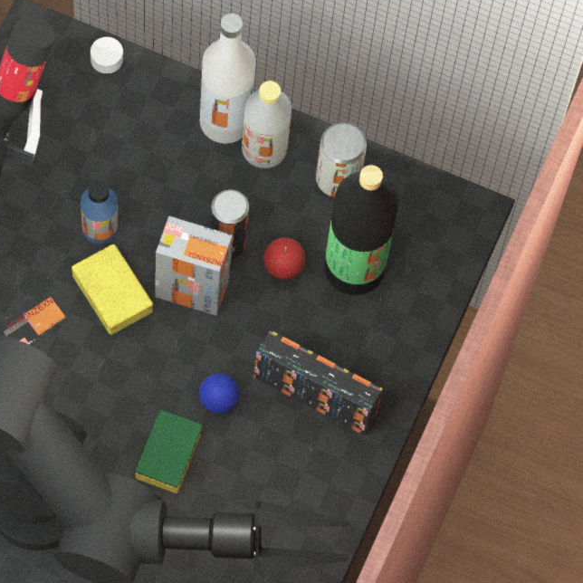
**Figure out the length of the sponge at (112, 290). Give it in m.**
close to 0.12 m

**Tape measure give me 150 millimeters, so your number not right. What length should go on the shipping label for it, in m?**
The stated value is 0.15 m.

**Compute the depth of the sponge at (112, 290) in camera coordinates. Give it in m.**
Depth: 4.92 m.

